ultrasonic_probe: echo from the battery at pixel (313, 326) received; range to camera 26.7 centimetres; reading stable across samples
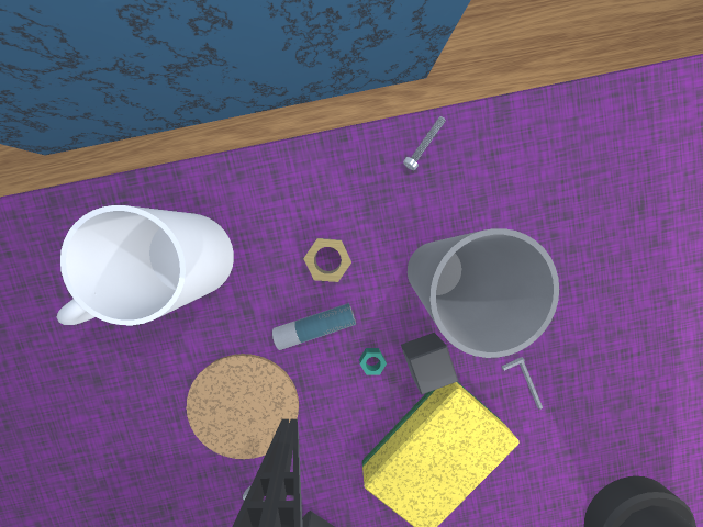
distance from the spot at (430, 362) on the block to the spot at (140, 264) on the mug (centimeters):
26.8
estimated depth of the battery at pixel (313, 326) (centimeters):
26.7
